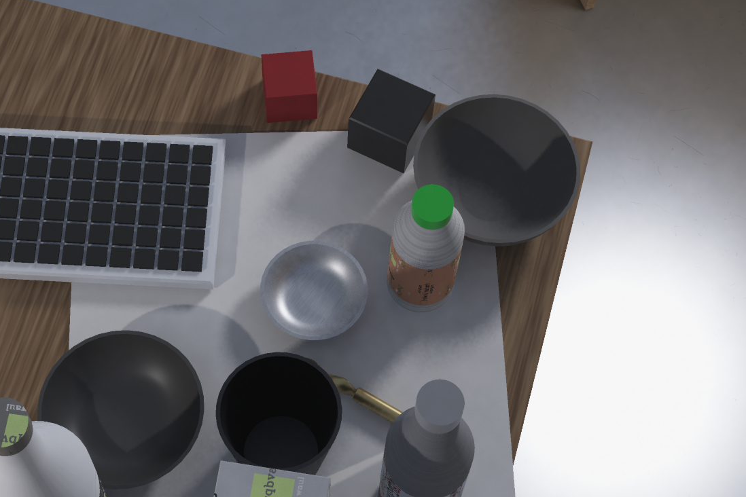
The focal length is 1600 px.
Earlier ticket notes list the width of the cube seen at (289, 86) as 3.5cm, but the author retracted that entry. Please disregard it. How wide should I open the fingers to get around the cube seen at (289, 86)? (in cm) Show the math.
Depth ≈ 130.8 cm
Edge pixels: (264, 88), (315, 84)
Span in pixels = √((315 - 264)² + (88 - 84)²) = 51 px
Physical span = depth · span in pixels / focal length = 130.8 · 51 / 1600 = 4.2 cm
